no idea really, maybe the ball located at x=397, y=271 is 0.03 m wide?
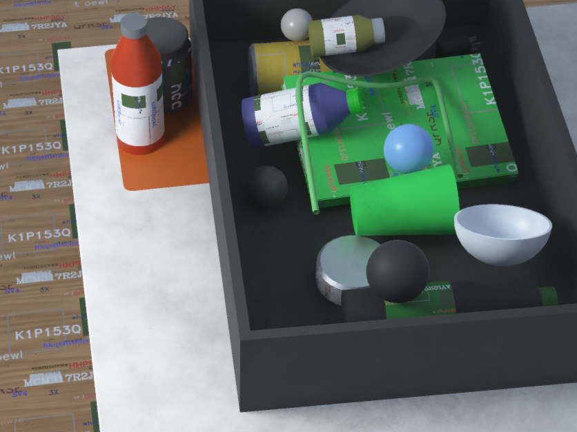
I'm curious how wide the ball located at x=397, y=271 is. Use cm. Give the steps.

Distance: about 168.2 cm
Opposite edges: (366, 271), (428, 271)
Span in pixels = 428 - 366 = 62 px
Focal length: about 1620 px
Physical span = distance * span in pixels / focal length = 168.2 * 62 / 1620 = 6.4 cm
